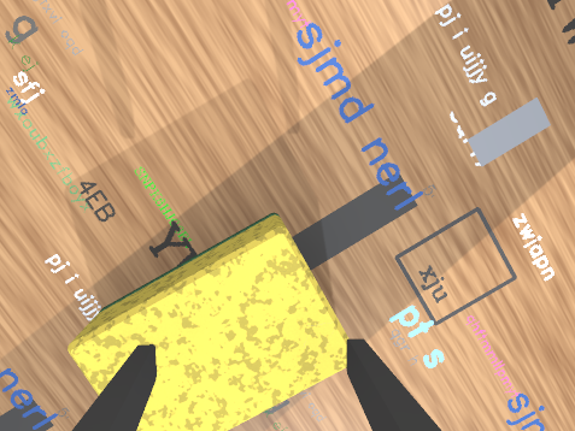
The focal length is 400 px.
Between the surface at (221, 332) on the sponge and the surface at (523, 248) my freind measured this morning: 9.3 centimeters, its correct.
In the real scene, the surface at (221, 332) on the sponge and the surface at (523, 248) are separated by 9.3 centimeters, point to point.
